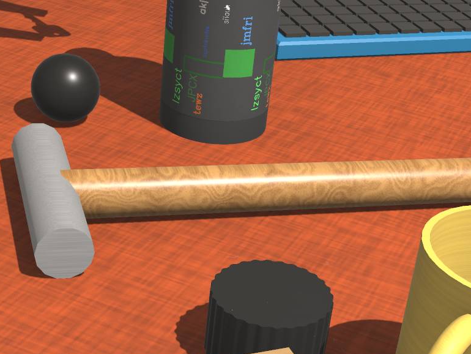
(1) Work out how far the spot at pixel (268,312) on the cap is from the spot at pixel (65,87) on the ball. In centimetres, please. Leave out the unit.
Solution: 24
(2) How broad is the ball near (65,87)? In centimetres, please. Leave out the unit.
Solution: 4
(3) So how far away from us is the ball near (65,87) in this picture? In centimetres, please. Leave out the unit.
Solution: 60
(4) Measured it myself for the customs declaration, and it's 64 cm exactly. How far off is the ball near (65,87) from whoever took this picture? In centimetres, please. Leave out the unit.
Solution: 64
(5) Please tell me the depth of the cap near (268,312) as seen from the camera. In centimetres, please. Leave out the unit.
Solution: 45
